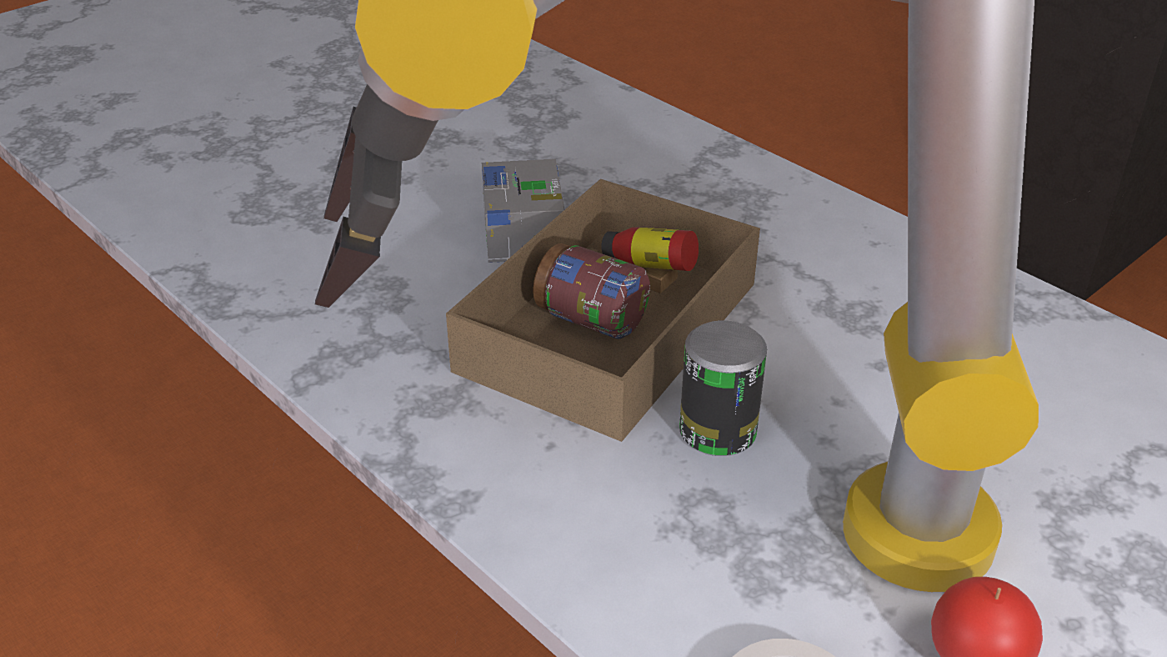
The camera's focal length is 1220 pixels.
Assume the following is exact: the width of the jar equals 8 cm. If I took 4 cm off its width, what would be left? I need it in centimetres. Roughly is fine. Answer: 4 cm
